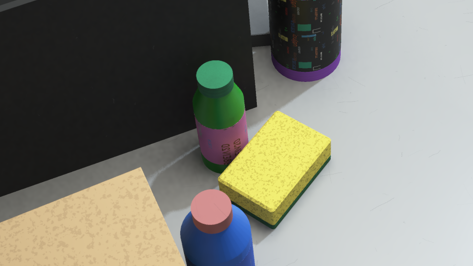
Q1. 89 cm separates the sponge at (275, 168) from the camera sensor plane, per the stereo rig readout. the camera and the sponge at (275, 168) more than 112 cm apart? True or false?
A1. False.

